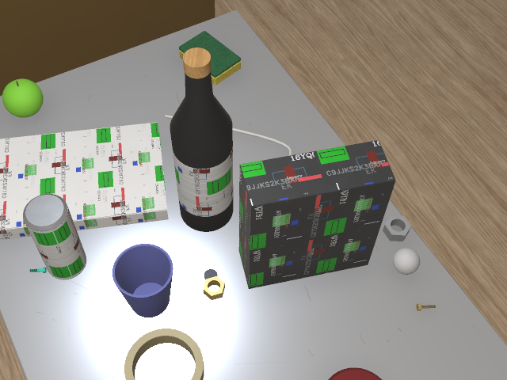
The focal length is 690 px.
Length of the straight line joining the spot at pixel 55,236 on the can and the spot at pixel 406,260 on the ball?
about 44.9 centimetres
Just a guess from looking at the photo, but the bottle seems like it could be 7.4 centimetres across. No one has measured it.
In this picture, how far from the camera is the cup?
about 91 centimetres
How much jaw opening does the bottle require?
about 7.3 centimetres
